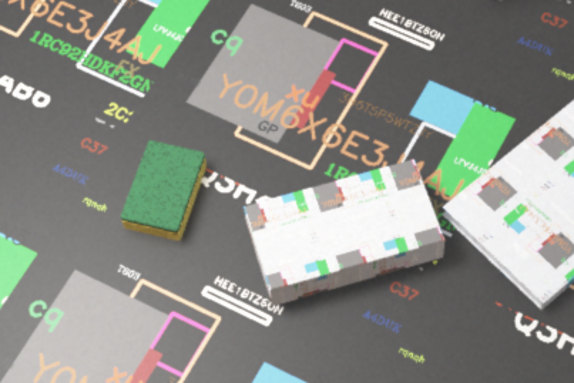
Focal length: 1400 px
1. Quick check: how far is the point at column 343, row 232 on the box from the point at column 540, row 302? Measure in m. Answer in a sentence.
It's about 0.2 meters.
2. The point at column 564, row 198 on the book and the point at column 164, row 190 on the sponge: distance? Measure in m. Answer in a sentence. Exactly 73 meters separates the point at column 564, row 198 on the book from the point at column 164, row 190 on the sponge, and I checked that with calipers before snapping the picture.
73 meters can't be right. It looks like about 0.39 meters.
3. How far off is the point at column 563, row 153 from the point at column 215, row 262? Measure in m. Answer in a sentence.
That's roughly 0.36 meters.
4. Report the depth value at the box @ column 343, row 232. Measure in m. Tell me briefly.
About 1.34 meters from the camera.
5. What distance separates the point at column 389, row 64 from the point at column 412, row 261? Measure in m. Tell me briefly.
Around 0.23 meters.
